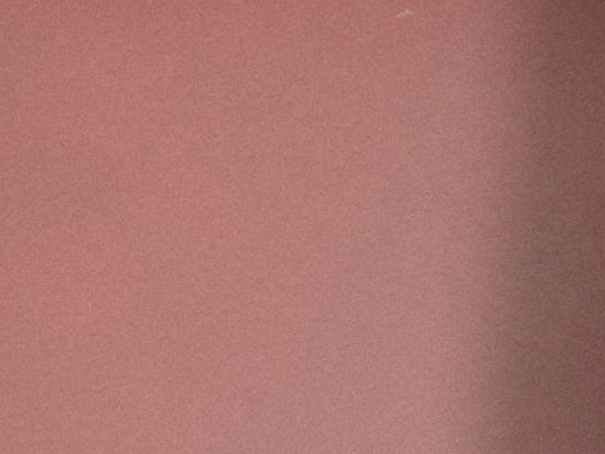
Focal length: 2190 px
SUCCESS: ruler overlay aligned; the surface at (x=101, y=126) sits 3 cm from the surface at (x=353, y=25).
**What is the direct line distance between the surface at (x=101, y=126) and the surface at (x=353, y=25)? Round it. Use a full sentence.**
Measured in 3D, the distance from the surface at (x=101, y=126) to the surface at (x=353, y=25) is 3 cm.

